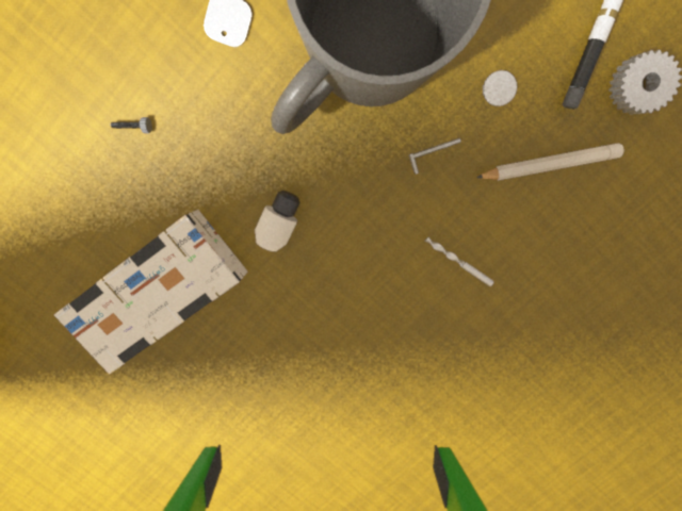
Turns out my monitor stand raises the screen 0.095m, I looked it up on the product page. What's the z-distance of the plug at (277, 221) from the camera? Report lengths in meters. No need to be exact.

0.26m.

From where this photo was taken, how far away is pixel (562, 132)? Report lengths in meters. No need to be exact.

0.27m.

